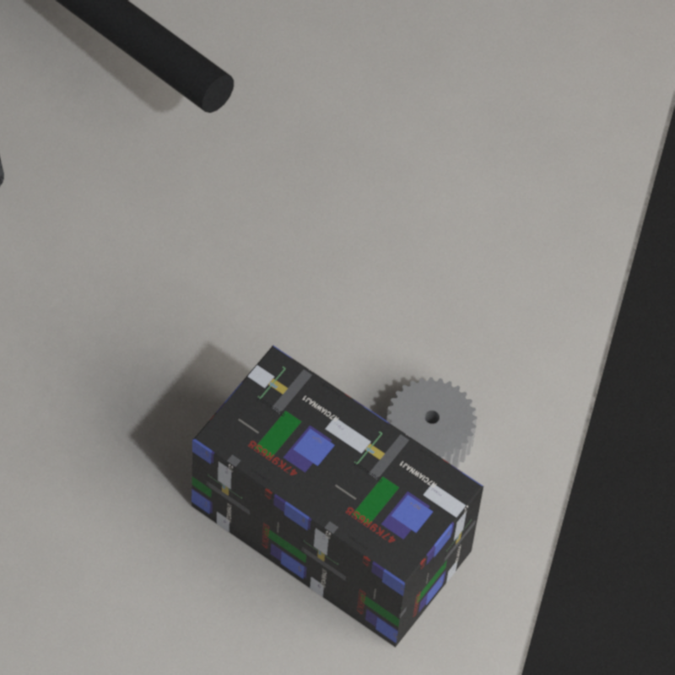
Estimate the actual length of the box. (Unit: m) 0.14
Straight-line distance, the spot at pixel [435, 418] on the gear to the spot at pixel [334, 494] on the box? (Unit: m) 0.11
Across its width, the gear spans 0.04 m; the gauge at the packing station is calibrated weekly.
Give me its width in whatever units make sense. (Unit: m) 0.04
